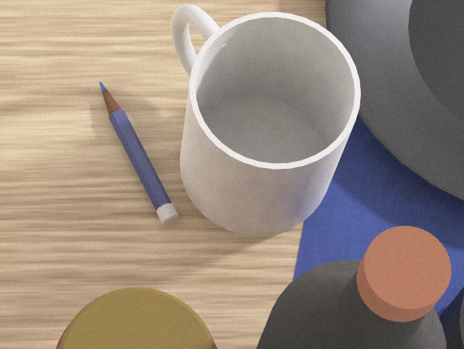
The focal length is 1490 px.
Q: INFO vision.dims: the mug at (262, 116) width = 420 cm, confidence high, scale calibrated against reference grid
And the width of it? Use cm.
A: About 8.9 cm, going by the photo. Is 420 cm a typo?
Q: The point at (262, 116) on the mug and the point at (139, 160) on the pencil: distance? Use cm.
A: 7.7 cm
